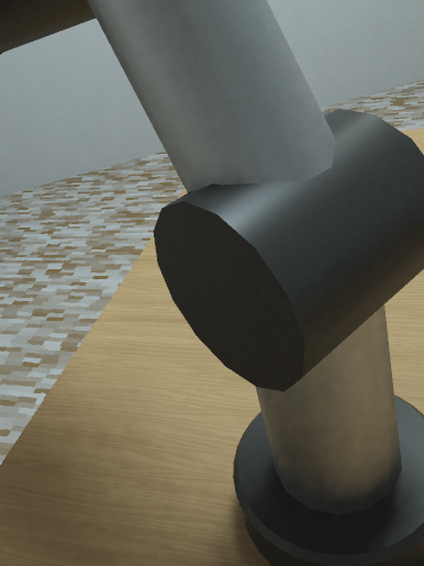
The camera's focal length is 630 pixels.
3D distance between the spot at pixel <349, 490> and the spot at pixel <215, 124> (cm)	22.7
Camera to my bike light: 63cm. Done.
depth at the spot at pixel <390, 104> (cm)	321.5
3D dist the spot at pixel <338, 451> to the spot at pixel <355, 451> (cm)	0.9
